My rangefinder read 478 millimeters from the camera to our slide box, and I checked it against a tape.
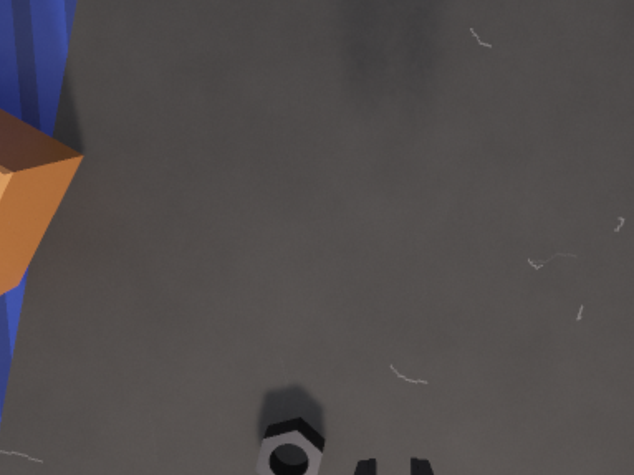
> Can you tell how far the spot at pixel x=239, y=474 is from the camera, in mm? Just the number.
263
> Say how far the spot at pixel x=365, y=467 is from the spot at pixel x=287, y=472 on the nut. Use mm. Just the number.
83
